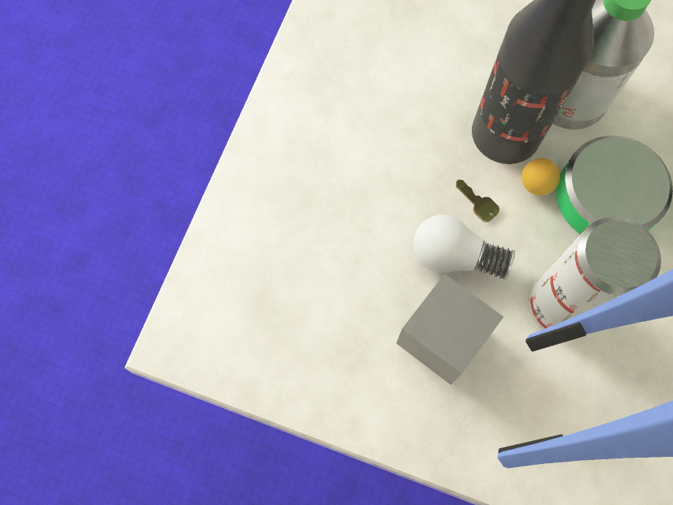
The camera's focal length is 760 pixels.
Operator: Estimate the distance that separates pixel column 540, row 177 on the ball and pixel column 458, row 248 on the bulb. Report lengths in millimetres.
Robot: 97 millimeters
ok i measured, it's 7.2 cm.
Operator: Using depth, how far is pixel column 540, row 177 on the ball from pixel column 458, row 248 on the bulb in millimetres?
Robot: 72 millimeters
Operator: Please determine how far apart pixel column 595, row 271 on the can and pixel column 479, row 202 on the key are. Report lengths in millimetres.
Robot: 125 millimeters
